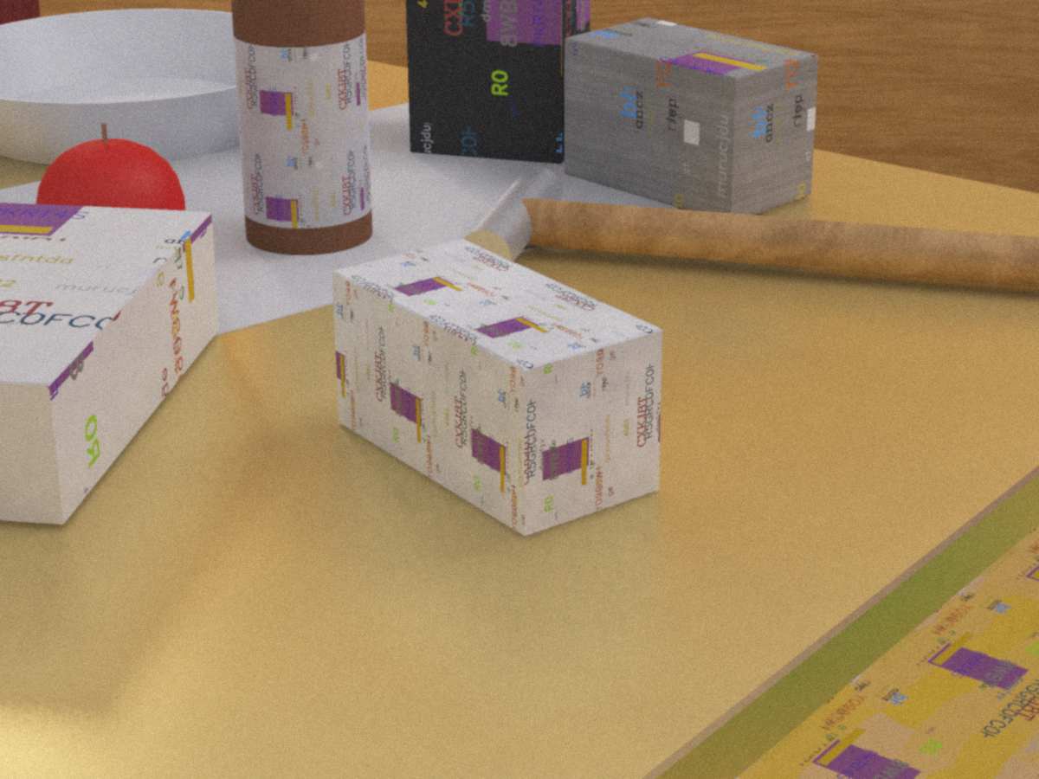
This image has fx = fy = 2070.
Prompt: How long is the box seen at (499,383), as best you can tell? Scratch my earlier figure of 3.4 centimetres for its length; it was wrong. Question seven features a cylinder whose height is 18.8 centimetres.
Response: approximately 15.2 centimetres

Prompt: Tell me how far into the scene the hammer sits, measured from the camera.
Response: approximately 104.8 centimetres

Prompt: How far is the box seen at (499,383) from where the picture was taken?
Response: approximately 77.6 centimetres

